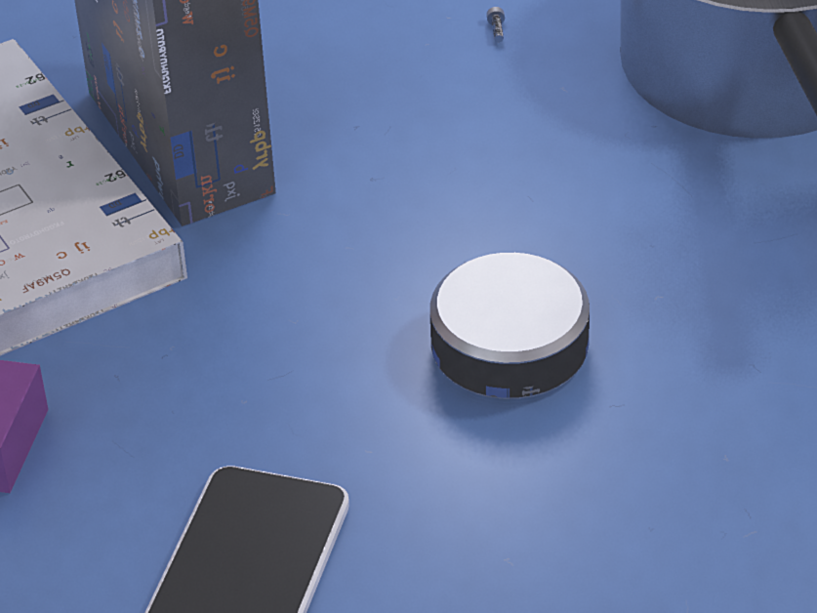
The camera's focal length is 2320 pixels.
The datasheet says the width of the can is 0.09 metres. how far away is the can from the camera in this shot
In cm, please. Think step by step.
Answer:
Real size = 9.0 cm (as stated)
Endpoints: (430, 326), (589, 326)
Size in the image = 589 - 430 = 159 px
Depth = focal length * real size / size in the image = 2320 * 9.0 / 159 = 131.3 cm
